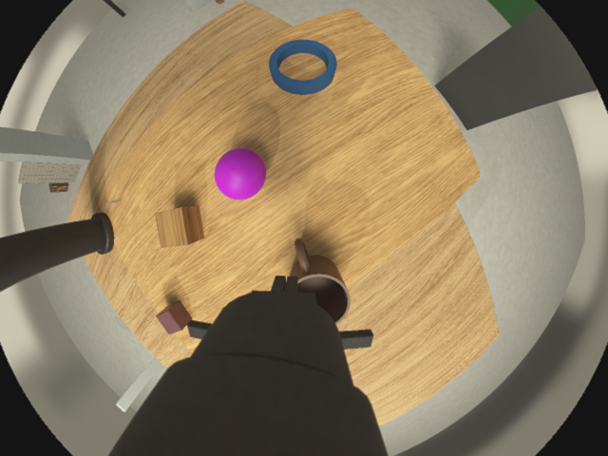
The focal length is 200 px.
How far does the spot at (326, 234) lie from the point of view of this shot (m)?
0.285 m.

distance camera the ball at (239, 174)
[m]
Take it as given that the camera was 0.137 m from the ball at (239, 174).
0.137 m.

